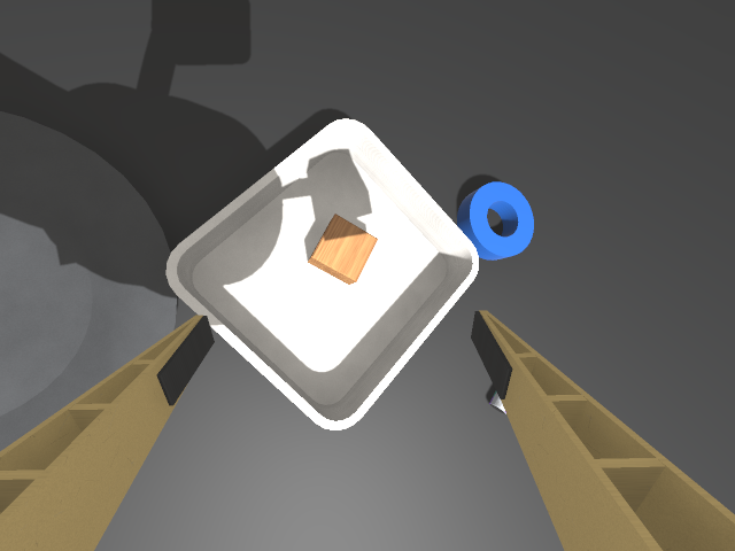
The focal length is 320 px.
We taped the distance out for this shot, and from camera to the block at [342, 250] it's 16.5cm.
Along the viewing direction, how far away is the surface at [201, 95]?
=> 17.4cm.
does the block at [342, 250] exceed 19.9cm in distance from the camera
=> No.
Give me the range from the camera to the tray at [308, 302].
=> 17.5cm.
